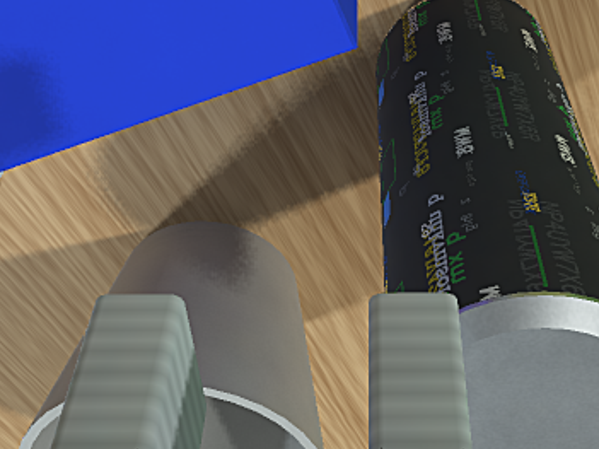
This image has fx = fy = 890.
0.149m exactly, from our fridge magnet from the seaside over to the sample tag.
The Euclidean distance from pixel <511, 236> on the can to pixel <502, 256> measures 0.006m.
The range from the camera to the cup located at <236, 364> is 0.252m.
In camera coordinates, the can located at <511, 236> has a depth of 0.165m.
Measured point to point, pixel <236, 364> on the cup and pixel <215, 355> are 0.006m apart.
